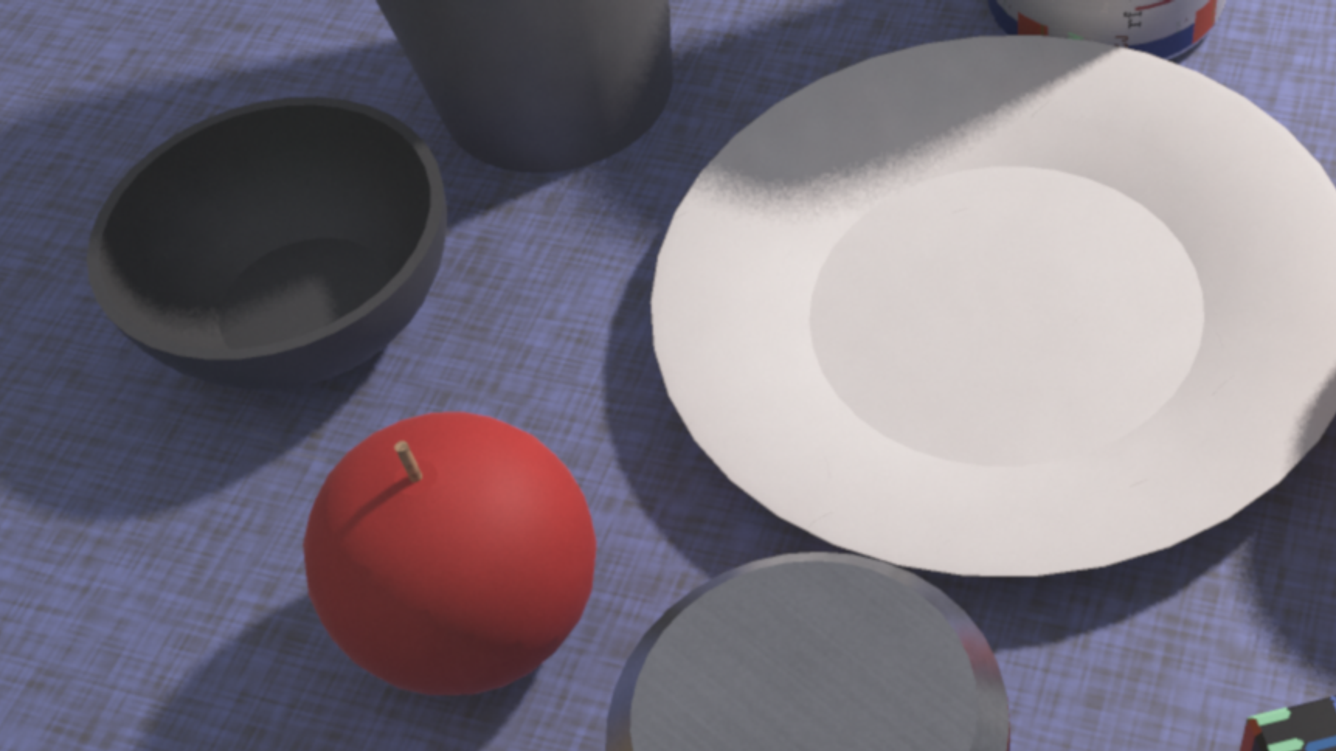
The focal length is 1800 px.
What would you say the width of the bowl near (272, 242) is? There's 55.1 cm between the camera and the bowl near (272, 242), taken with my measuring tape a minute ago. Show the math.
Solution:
Distance = 55.1 cm, as given
Opposite edges: (89, 242), (444, 242)
Span in the image = 444 - 89 = 355 px
Actual span = distance * span in the image / focal length = 55.1 * 355 / 1800 = 10.9 cm
